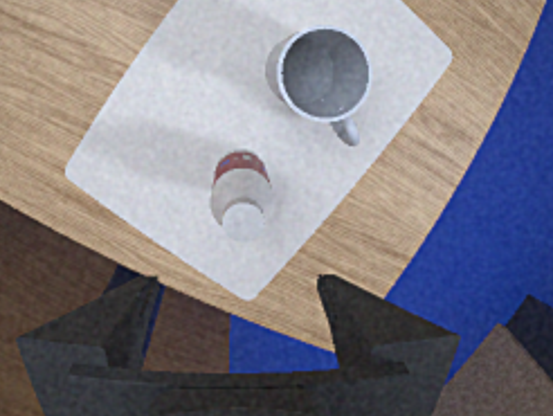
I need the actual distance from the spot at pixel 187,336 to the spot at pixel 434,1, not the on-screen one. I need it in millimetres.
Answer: Around 858 millimetres.
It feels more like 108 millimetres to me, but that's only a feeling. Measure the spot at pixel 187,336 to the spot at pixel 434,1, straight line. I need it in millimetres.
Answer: Straight line: 858 millimetres.
